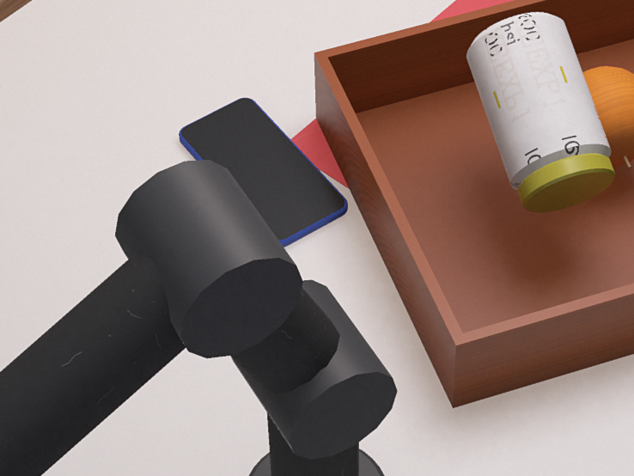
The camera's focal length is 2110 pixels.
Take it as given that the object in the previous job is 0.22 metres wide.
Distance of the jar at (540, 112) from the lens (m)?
1.51 metres

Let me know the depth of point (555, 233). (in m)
1.6 metres

